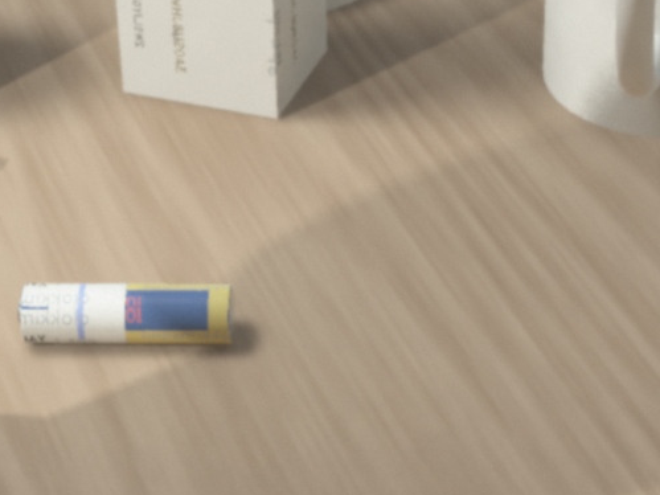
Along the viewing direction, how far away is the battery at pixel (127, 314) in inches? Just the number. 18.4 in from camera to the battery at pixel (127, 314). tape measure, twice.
18.4
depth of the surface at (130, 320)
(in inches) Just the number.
18.4
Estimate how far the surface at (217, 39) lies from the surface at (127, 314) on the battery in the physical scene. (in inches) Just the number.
3.5
